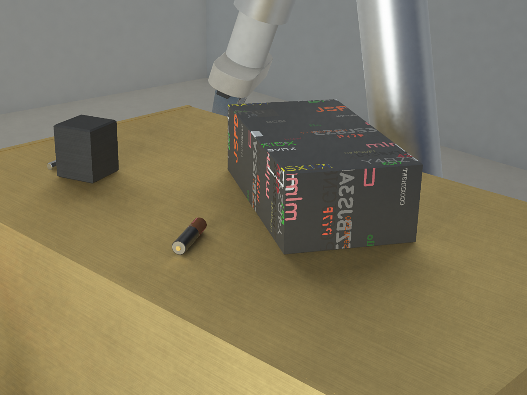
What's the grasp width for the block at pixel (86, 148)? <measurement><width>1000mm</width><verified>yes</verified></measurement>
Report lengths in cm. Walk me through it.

1000mm can't be right, so I'll go by the picture.
Distance ≈ 70.8 cm
Edge pixels: (55, 150), (117, 147)
Size in the image = sqrt((117 - 55)^2 + (150 - 147)^2) = 62 px
Focal length ≈ 840 px
Physical size = distance * size in the image / focal length = 70.8 * 62 / 840 = 5.2 cm
